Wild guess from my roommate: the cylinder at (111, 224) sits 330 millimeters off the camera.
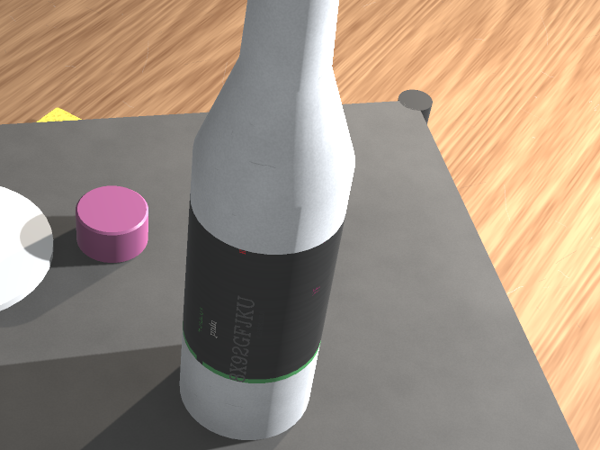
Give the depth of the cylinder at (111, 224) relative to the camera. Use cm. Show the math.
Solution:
Physical size ≈ 3.5 cm
Opposite edges: (76, 224), (147, 224)
Size in pixels = 147 − 76 = 71 px
Focal length ≈ 1120 px
Depth = focal length × physical size / size in pixels = 1120 × 3.5 / 71 = 55.2 cm
